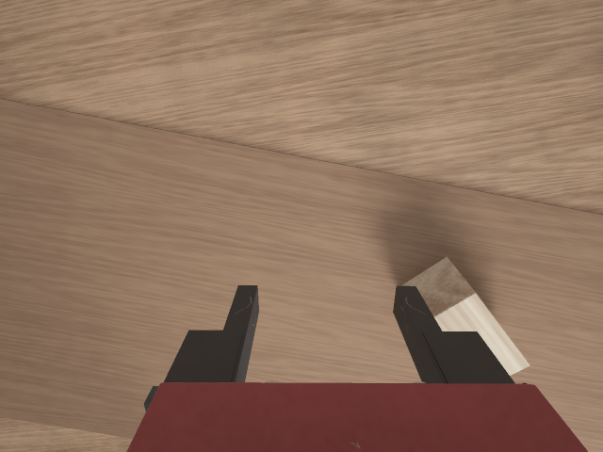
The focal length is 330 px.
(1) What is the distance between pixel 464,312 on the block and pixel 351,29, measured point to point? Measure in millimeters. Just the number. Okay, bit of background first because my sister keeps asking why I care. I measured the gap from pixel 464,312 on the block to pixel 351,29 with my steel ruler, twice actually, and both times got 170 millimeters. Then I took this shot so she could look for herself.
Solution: 170
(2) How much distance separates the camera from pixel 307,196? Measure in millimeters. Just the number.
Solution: 212
